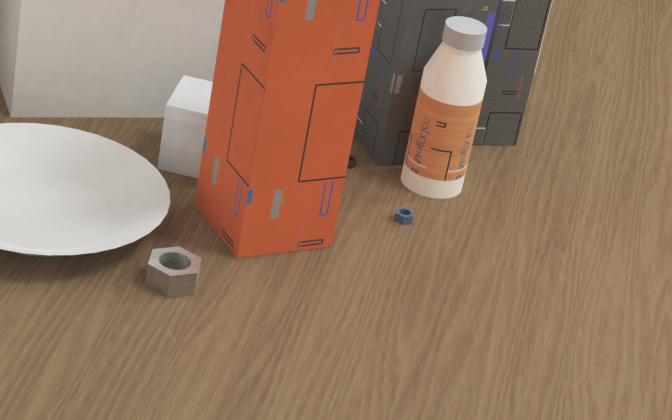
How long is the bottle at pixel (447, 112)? approx. 0.13 m
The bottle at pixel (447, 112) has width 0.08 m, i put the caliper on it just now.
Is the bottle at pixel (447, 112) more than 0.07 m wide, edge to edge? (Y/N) Y
